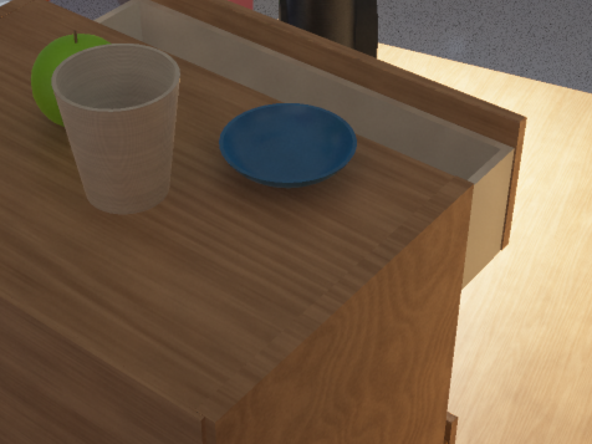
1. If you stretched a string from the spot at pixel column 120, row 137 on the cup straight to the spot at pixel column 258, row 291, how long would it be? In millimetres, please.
139 millimeters.
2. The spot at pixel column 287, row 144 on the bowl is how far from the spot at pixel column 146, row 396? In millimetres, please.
261 millimeters.
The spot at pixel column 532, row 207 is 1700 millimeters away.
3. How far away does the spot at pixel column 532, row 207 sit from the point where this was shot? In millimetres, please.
1700 millimeters.
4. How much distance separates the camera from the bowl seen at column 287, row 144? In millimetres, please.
945 millimeters.
